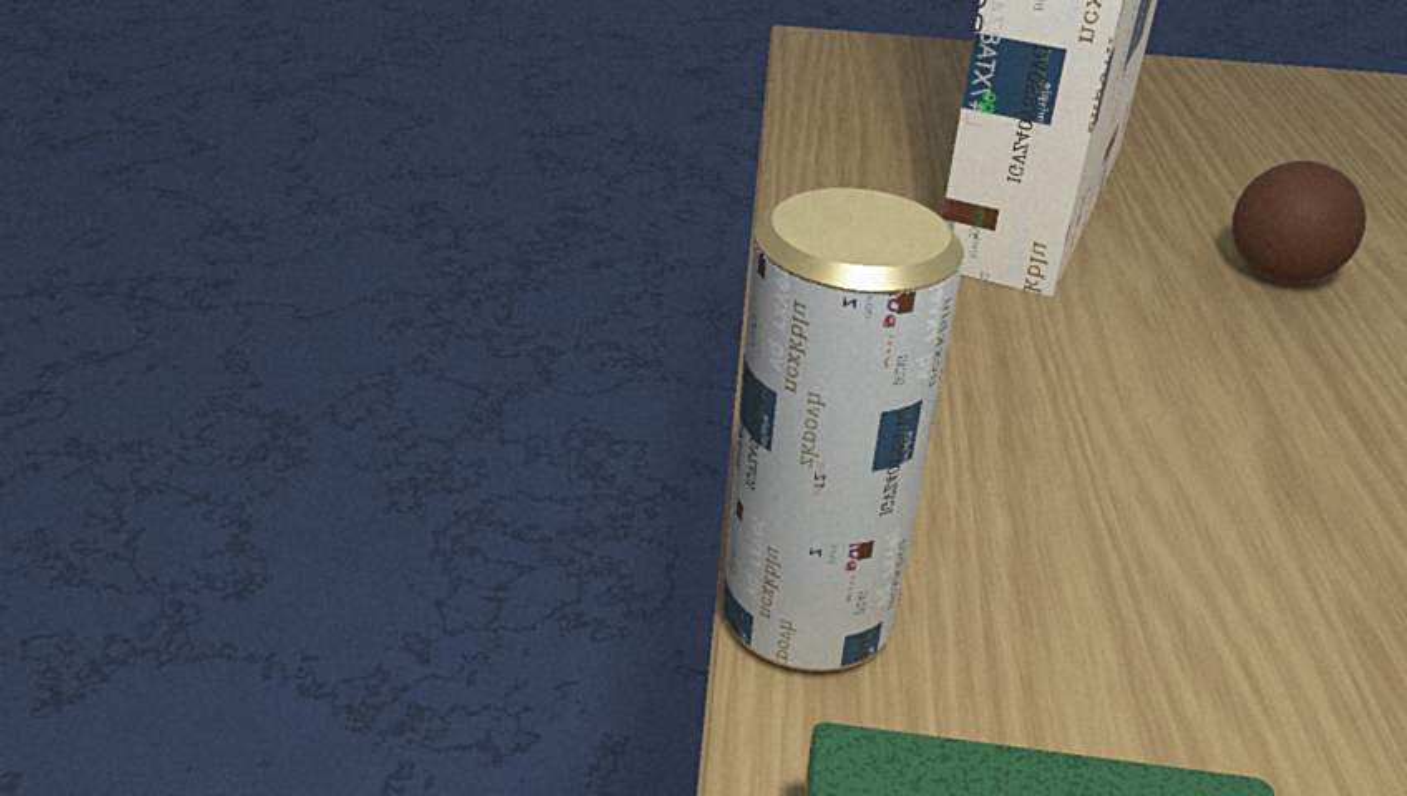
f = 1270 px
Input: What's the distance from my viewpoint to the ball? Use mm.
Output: 568 millimeters from the camera.
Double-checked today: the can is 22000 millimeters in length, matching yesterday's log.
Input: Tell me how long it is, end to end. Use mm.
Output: It looks closer to 138 millimeters, so I'd double-check that 22000 millimeters.
